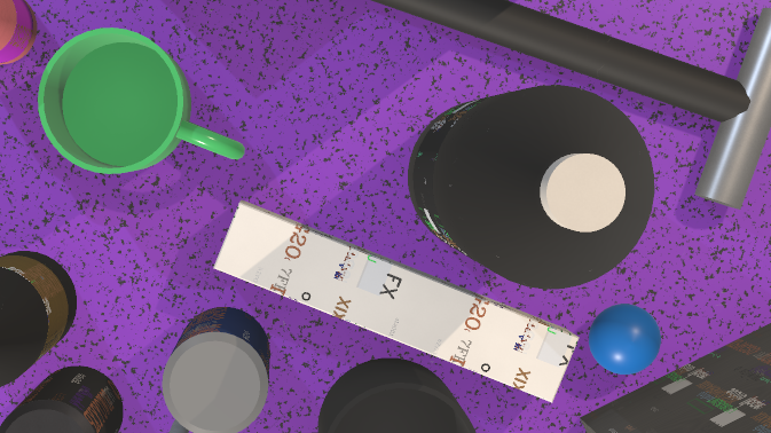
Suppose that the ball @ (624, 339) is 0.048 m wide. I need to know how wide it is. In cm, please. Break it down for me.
Actual size = 4.8 cm (your figure)
There's nothing to calculate: the width is 4.8 cm.
